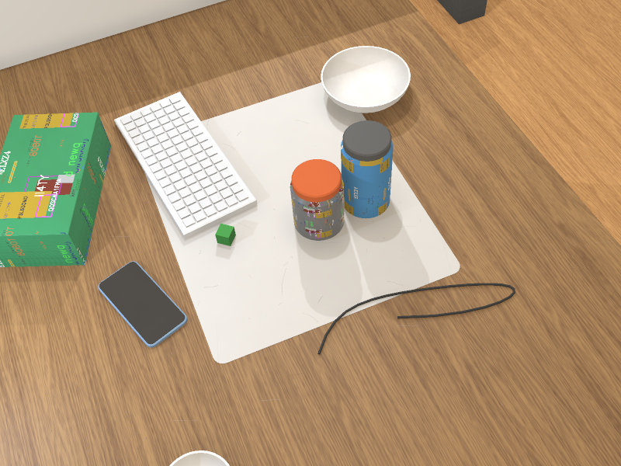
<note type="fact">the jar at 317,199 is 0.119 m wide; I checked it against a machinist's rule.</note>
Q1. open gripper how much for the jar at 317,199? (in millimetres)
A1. 119 millimeters wide.

